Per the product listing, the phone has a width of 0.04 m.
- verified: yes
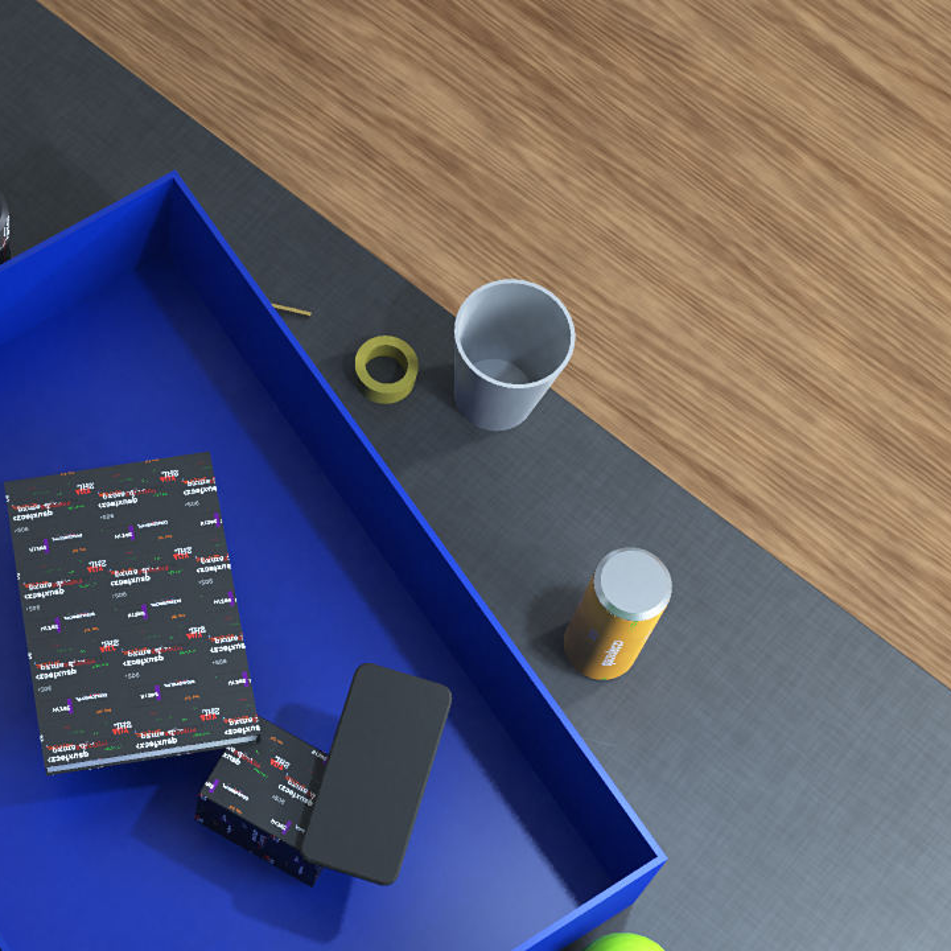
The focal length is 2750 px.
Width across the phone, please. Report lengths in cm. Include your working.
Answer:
Physical span = 4.0 cm, as given
Answer: 4.0 cm
